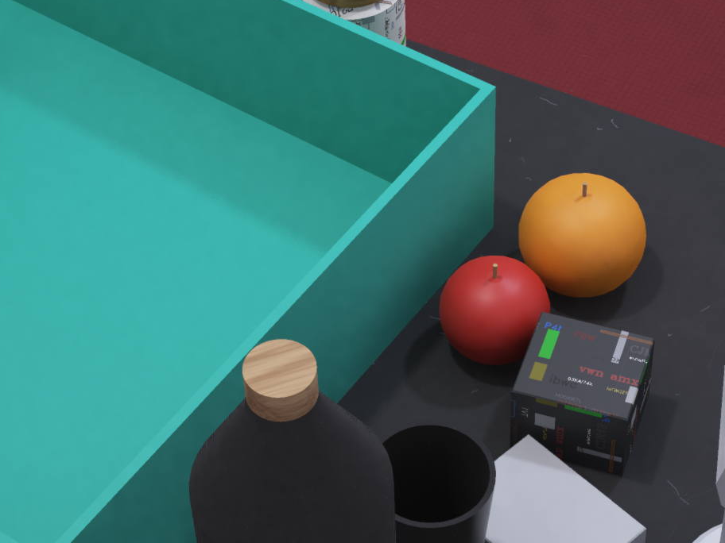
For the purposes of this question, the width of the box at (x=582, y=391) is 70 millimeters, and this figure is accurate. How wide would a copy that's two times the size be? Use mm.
140 millimeters
